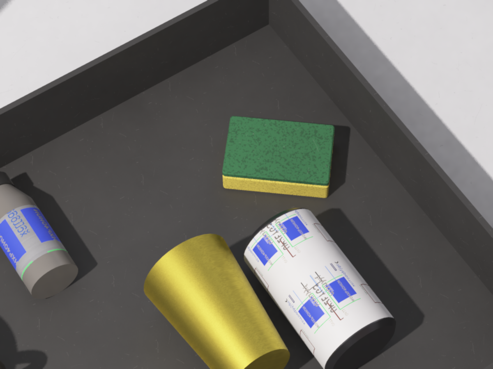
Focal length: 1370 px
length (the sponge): 8.8 cm
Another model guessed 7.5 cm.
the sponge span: 8.8 cm
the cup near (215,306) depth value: 101.6 cm
